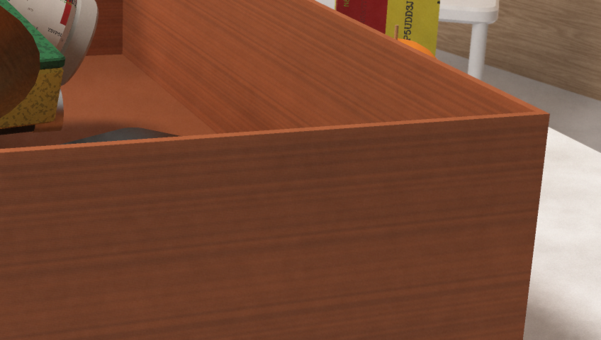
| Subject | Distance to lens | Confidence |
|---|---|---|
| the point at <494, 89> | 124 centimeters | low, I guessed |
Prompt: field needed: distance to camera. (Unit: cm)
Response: 54.5 centimeters.

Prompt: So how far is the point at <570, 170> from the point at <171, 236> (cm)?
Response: 43.9 centimeters.

